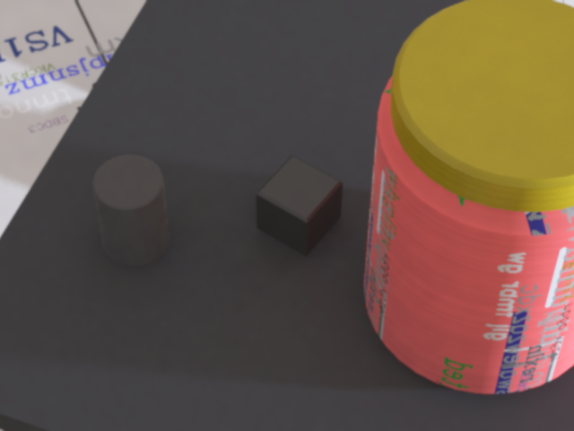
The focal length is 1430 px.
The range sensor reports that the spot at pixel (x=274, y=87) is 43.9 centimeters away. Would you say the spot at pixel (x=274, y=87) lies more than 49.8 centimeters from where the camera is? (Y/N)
N

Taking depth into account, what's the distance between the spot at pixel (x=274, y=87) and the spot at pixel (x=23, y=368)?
12 centimeters

